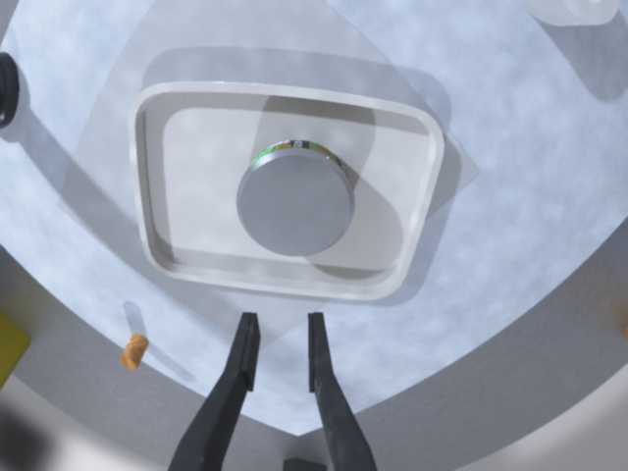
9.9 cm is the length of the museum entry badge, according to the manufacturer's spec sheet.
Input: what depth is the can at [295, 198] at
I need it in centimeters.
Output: 20.4
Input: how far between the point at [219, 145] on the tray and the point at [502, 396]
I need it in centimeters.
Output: 271.9
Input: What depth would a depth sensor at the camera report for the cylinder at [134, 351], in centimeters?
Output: 31.5
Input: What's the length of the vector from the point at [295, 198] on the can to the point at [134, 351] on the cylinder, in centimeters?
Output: 29.7
